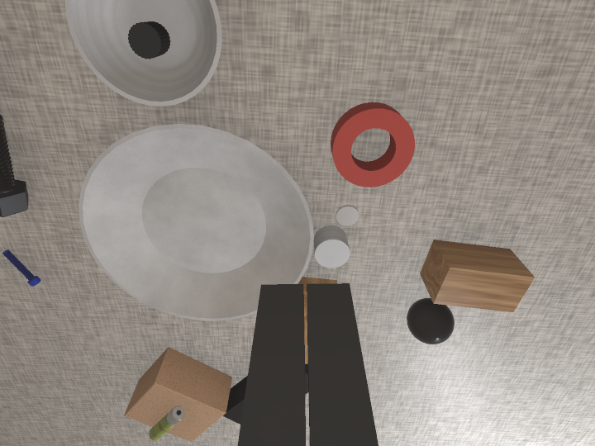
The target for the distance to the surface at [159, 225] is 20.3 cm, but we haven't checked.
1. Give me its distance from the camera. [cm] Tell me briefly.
The scene depth at the surface at [159, 225] is 31 cm.
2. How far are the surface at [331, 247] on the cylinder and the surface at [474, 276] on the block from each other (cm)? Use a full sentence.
The segment joining the surface at [331, 247] on the cylinder and the surface at [474, 276] on the block has a length of 11.8 cm.
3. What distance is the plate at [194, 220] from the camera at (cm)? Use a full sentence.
The camera is separated from the plate at [194, 220] by 30.7 cm.
